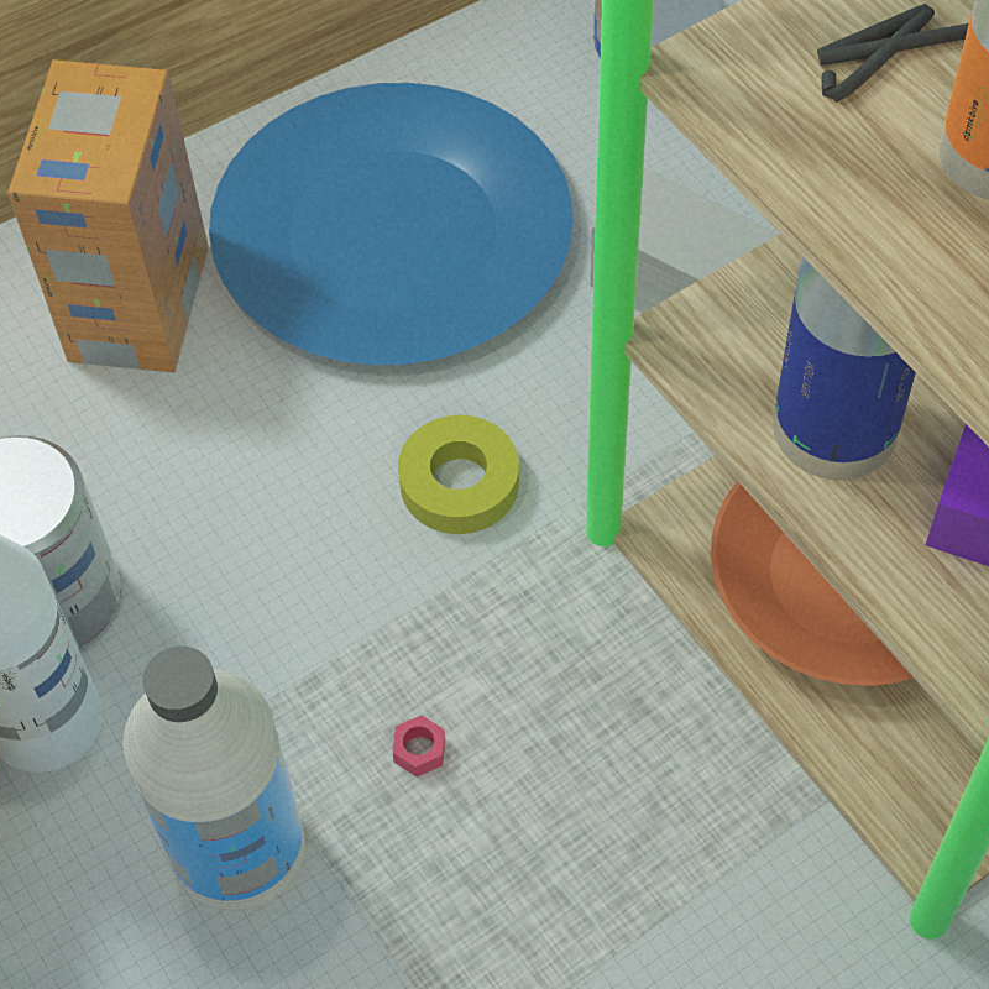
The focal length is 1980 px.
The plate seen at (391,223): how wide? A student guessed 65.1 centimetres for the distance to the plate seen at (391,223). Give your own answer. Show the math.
Depth: about 120.3 cm
Endpoints: (210, 223), (573, 223)
Span in pixels = 573 - 210 = 363 px
True span = depth * span in pixels / focal length = 120.3 * 363 / 1980 = 22.1 cm
